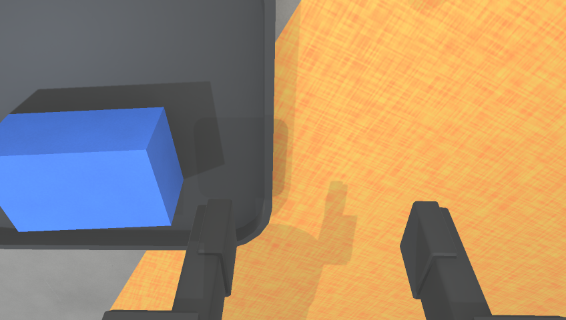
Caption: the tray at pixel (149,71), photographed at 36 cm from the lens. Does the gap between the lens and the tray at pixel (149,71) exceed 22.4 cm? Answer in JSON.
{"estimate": true}

